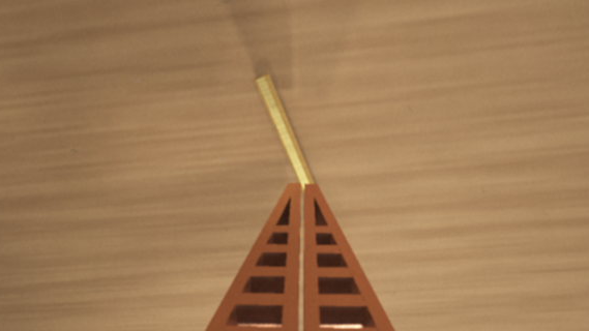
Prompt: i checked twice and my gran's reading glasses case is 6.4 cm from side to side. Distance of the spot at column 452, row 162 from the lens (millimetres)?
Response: 136

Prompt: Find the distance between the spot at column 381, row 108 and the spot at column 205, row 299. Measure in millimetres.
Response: 125

